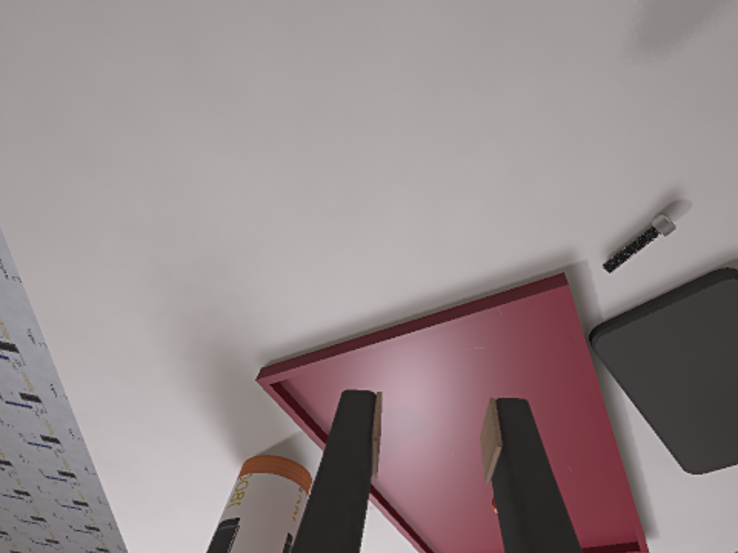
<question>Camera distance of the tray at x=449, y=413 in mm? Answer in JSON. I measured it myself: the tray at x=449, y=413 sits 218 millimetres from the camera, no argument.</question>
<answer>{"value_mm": 218}</answer>
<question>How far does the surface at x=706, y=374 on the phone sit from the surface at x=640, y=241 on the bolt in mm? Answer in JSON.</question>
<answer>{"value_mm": 79}</answer>
